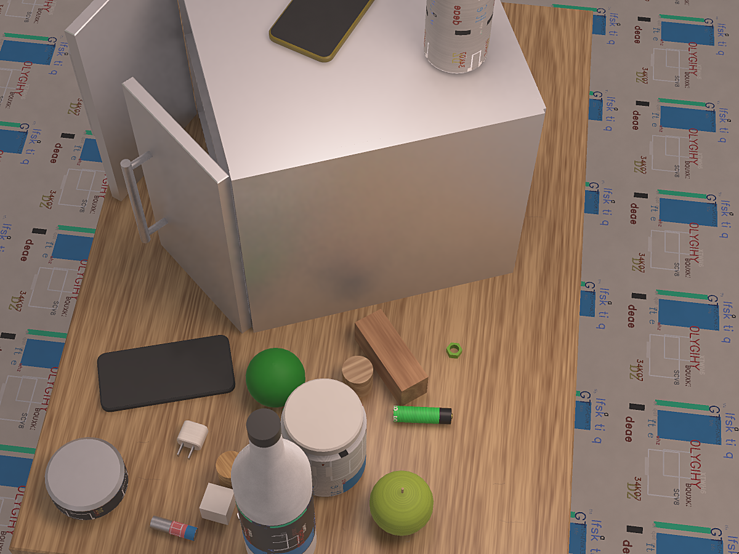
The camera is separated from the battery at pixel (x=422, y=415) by 1.44 m.
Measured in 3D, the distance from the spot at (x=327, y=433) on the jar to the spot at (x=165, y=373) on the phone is 0.25 m.
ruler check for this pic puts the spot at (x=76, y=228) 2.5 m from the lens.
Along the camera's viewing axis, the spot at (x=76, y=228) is 2.5 m out.
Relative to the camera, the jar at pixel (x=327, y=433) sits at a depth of 1.28 m.
